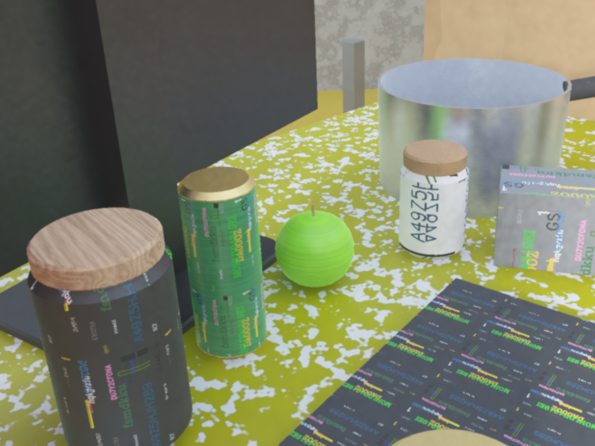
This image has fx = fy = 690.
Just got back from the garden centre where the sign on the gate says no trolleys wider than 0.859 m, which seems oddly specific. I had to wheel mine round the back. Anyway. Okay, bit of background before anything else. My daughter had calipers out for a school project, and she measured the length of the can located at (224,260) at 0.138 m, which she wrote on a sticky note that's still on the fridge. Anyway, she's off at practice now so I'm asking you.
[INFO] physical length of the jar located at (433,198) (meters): 0.105
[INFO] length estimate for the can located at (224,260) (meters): 0.138
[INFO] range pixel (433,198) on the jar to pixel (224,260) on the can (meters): 0.211
